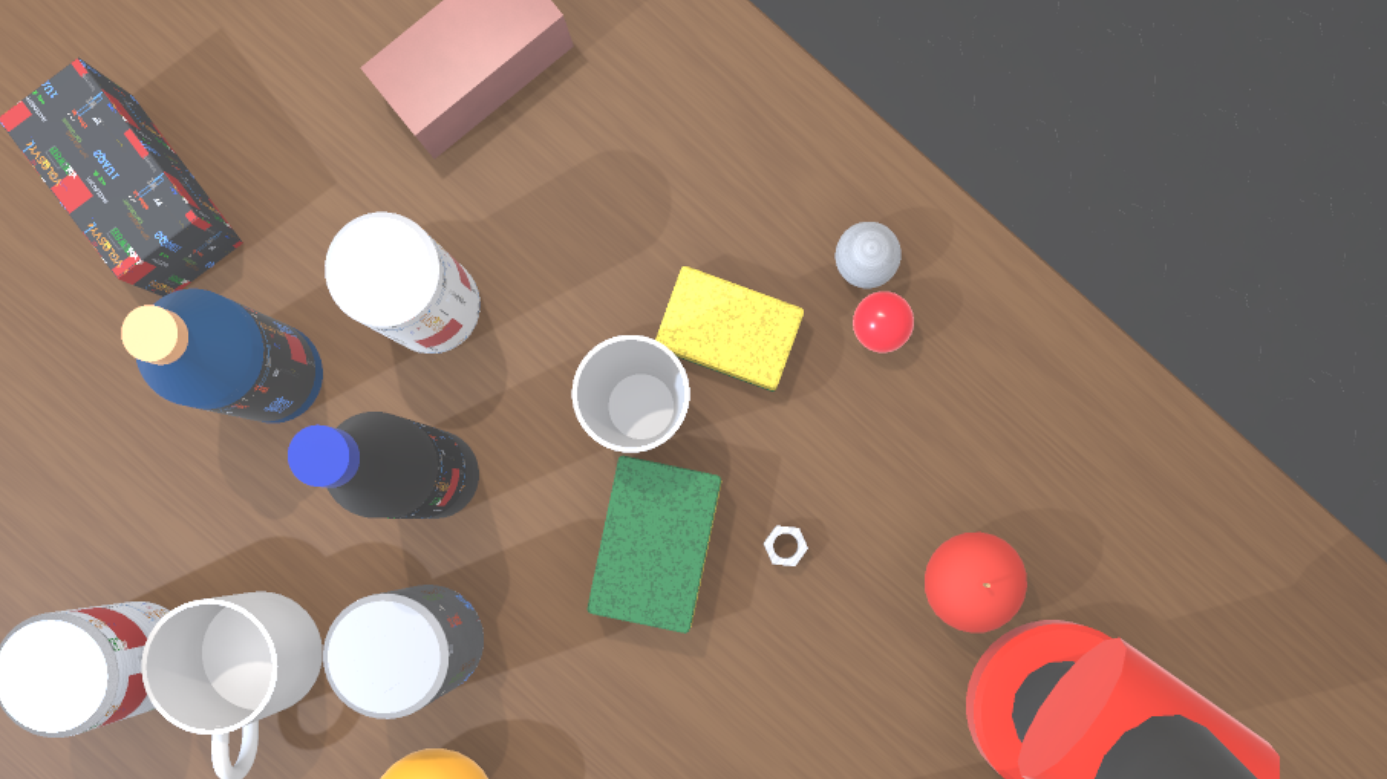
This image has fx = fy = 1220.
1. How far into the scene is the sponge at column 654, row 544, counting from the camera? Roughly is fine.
31 inches.
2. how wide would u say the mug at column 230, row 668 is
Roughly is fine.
4 inches.
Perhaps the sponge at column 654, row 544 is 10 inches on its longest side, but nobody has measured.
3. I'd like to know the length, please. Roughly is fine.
4 inches.
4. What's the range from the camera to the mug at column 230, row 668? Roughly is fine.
32 inches.
